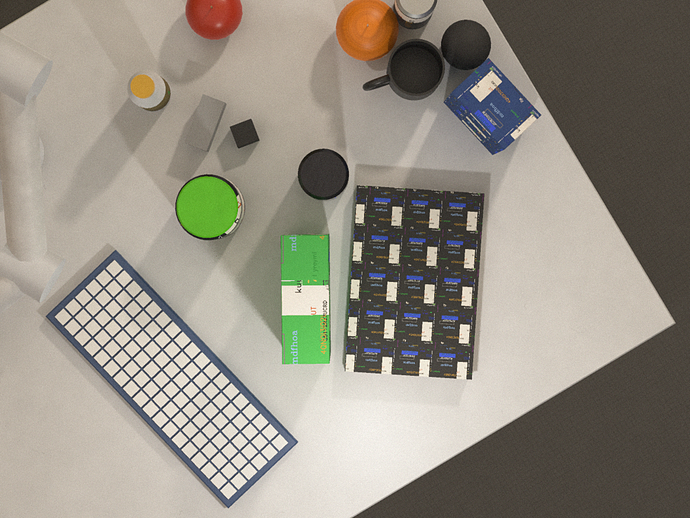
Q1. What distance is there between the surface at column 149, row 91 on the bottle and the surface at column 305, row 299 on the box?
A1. Looks like 34 cm.

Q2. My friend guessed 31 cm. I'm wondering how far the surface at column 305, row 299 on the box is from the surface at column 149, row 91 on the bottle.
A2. 34 cm

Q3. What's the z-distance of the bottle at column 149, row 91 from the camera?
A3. About 214 cm.

